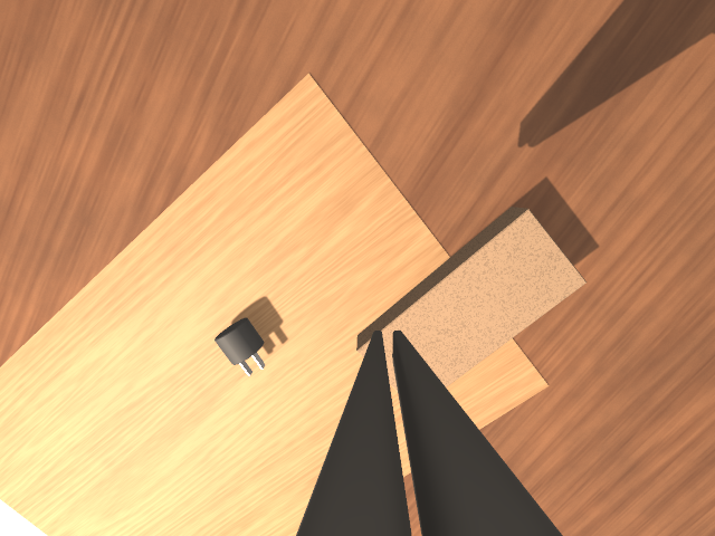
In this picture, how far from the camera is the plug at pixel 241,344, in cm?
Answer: 24.8
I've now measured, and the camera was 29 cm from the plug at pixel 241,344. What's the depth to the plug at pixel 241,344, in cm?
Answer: 29
